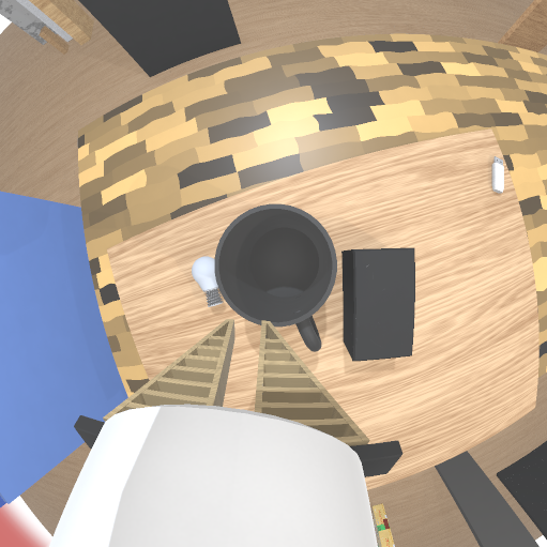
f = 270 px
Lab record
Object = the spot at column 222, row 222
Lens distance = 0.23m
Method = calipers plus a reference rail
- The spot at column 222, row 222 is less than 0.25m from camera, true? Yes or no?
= yes
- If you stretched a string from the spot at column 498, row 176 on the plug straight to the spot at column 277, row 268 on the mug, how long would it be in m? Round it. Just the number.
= 0.24
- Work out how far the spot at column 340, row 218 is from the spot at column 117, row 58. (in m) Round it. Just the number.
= 1.66
